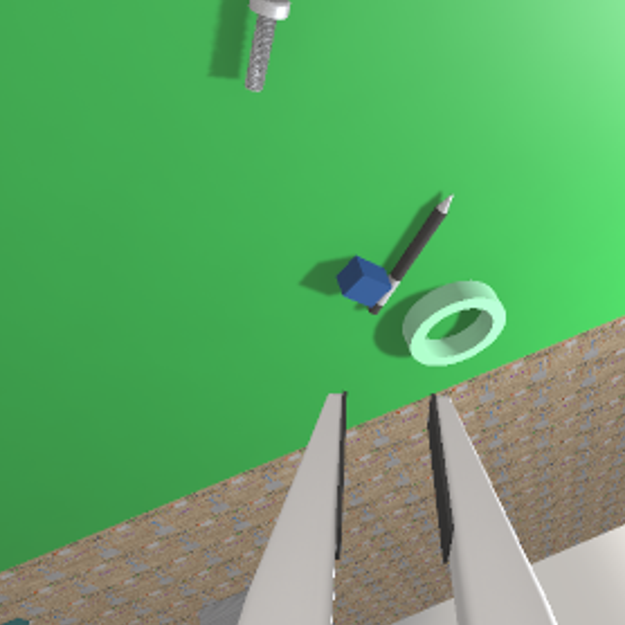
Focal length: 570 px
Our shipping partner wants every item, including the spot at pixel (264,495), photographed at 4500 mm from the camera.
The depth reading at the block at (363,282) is 483 mm.
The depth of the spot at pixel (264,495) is 2416 mm.
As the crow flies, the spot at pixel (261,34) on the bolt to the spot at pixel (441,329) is 386 mm.
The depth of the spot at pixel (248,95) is 355 mm.
